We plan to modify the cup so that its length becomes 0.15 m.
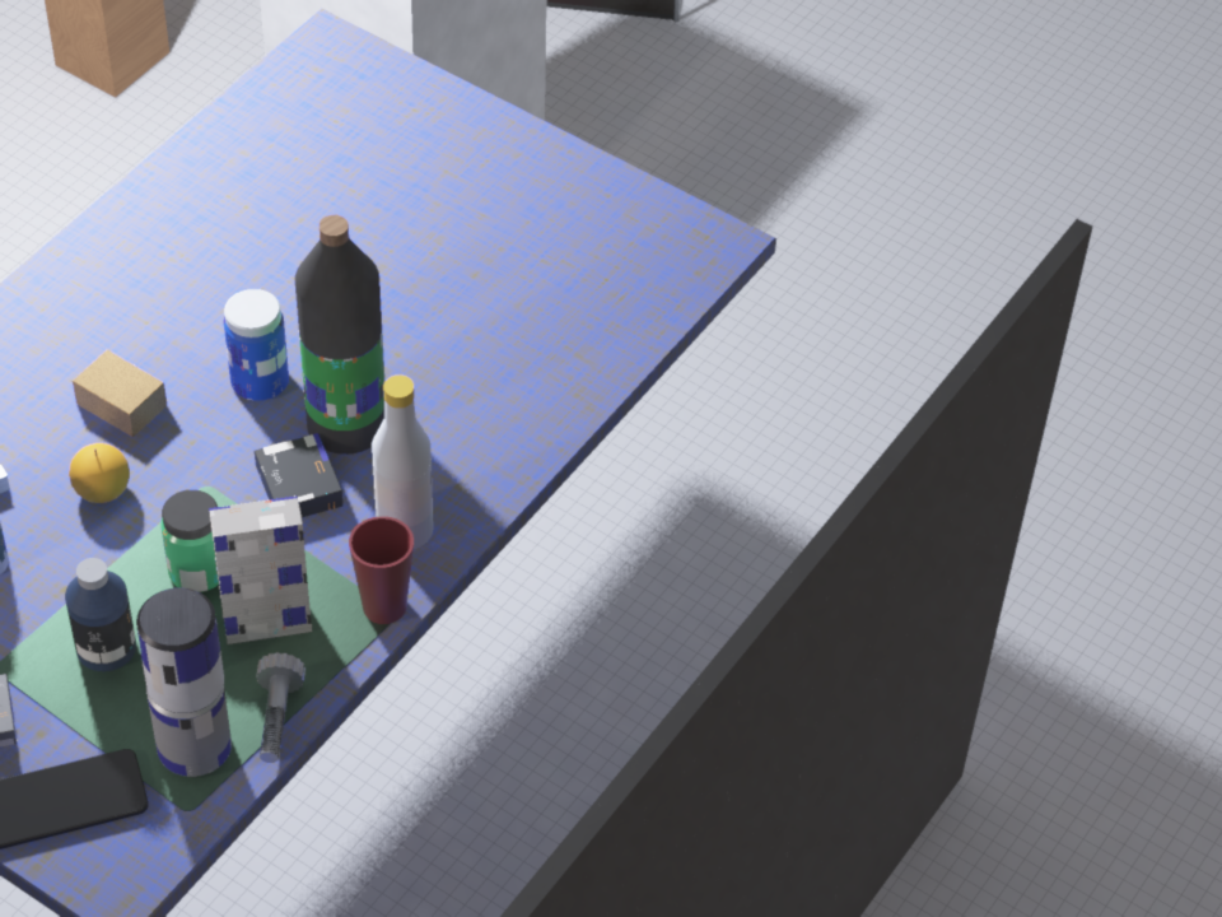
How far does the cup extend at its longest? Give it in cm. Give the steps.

Depth ≈ 280.2 cm
Edge pixels: (381, 516), (381, 623)
Apparent size = 623 - 516 = 107 px
Focal length ≈ 2730 px
Actual size = depth * apparent size / focal length = 280.2 * 107 / 2730 = 11.0 cm
